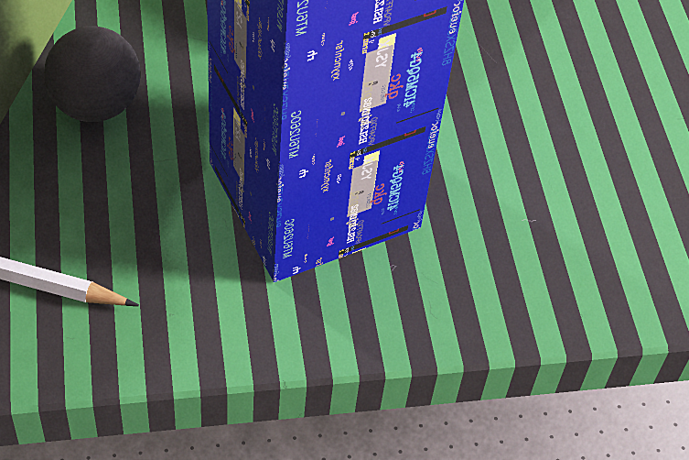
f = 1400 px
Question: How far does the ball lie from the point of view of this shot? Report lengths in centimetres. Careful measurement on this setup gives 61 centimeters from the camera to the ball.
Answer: 61 centimeters.

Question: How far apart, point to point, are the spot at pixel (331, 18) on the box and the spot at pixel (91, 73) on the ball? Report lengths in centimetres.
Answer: Approx. 16.8 centimeters.

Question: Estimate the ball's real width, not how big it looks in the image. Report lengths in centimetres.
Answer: Approx. 4.2 centimeters.

